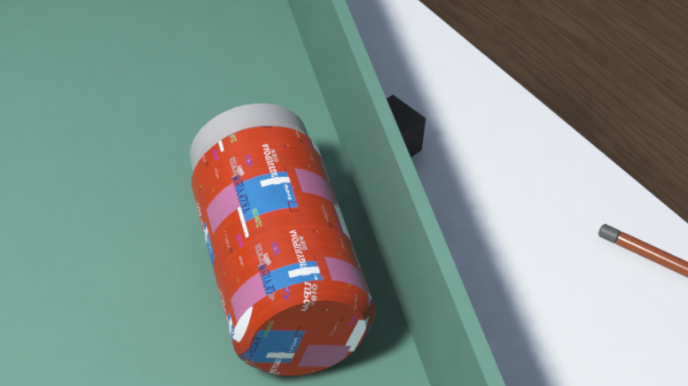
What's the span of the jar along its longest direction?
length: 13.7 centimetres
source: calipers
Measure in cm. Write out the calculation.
Physical size ≈ 13.7 cm (given)
No estimate is needed, so the answer is 13.7 cm.
